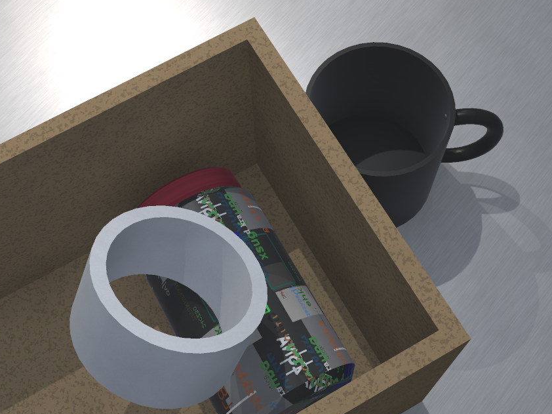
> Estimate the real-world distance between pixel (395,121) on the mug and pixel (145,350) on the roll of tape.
11.5 inches.
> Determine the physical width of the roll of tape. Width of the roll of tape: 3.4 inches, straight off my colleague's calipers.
3.4 inches.
